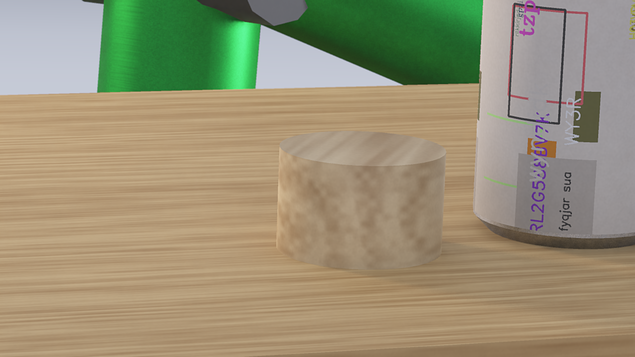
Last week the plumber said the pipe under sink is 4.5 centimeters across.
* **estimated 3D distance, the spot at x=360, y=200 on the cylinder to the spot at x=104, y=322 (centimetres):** 8.3
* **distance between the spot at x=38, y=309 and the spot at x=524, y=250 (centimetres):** 14
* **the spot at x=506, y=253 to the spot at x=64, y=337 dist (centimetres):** 14
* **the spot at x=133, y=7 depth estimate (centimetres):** 96.5
